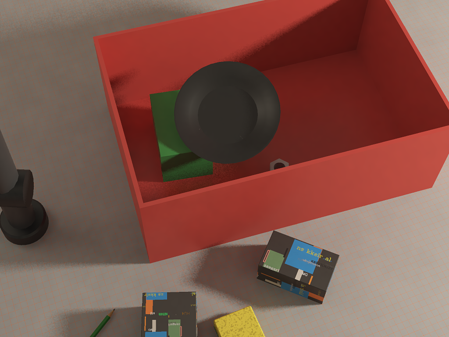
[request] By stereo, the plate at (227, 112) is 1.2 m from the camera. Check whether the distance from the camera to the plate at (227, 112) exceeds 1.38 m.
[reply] no
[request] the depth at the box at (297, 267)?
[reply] about 1.11 m
